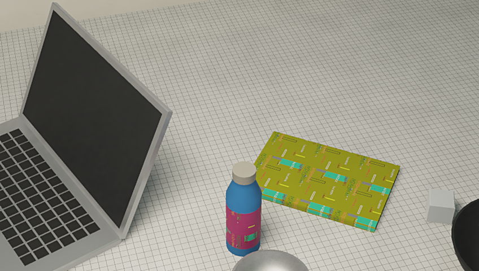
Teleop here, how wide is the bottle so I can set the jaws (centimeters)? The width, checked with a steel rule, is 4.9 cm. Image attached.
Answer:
4.9 cm.
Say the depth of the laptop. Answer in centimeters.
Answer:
127.6 cm.
